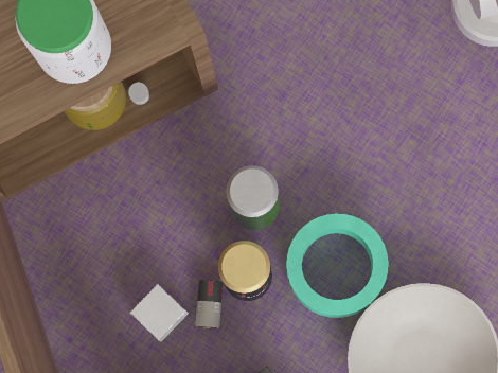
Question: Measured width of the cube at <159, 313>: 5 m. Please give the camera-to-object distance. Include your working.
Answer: 5 m can't be right, so I'll go by the picture.
True size ≈ 4.6 cm
Opposite edges: (144, 297), (174, 328)
Apparent size = sqrt((174 - 144)^2 + (328 - 297)^2) = 43 px
Focal length ≈ 1820 px
Depth = focal length * true size / apparent size = 1820 * 4.6 / 43 = 194.7 cm
